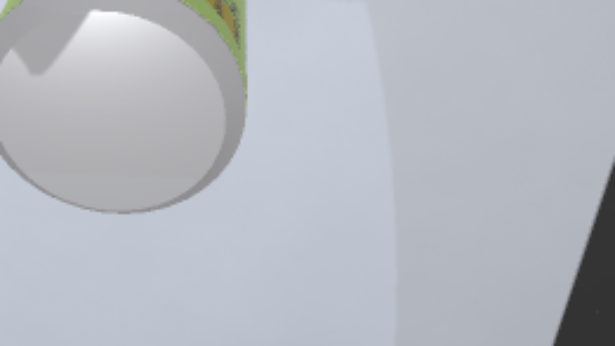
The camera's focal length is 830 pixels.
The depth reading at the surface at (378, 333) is 39 cm.
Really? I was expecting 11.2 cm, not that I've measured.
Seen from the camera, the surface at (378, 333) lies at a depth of 39 cm.
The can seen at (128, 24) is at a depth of 14.6 cm.
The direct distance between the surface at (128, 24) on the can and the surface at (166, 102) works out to 1.7 cm.
